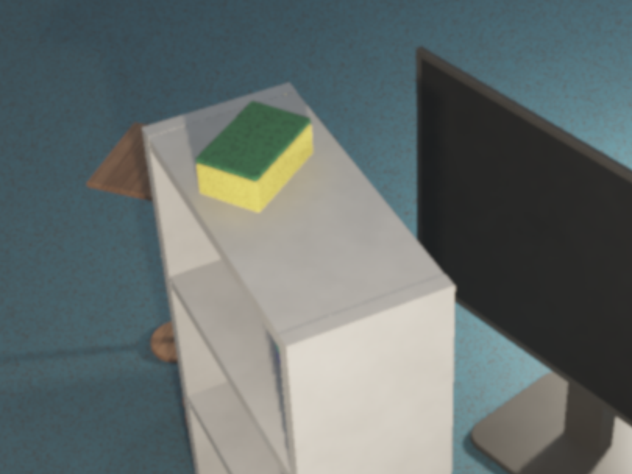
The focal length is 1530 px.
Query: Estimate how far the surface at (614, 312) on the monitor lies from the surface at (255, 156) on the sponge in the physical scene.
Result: 50 cm
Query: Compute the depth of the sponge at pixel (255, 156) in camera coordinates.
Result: 133 cm
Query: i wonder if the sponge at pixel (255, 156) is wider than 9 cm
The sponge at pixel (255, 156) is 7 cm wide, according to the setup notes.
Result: no
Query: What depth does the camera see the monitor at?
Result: 158 cm
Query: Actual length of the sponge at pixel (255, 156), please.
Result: 10 cm
